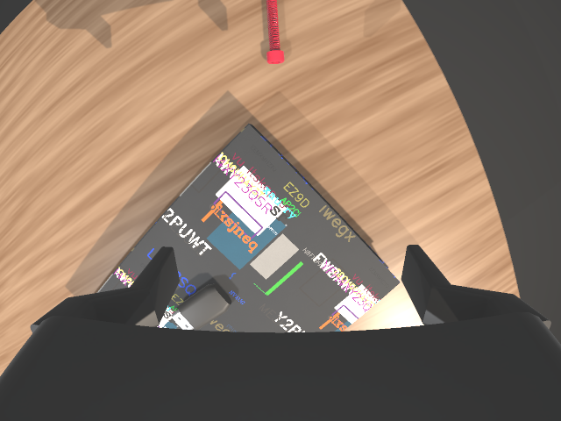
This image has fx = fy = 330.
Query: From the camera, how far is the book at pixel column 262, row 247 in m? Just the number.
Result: 0.225
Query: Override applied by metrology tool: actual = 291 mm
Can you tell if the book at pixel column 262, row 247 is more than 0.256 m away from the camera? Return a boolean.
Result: true
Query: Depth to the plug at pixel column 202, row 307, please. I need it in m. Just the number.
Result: 0.288
